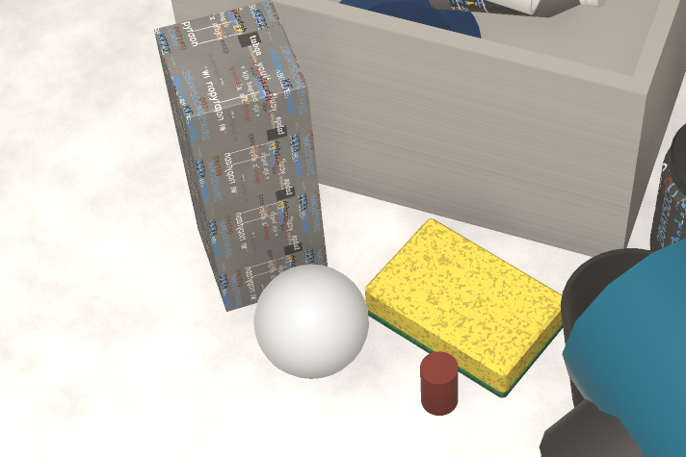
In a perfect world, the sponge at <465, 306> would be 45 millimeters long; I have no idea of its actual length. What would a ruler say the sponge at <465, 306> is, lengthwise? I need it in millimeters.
113 millimeters

